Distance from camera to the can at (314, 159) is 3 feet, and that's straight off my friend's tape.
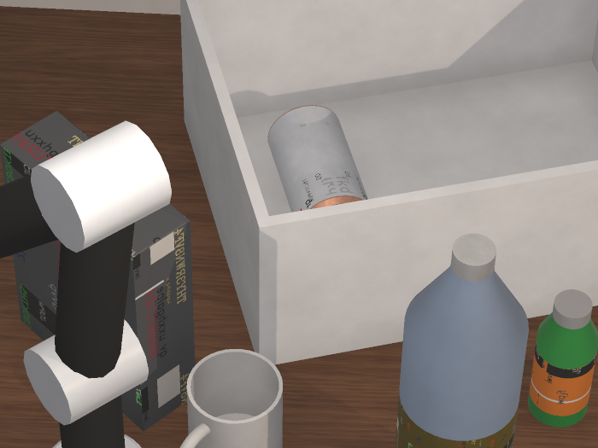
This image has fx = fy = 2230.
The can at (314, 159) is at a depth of 3 feet.
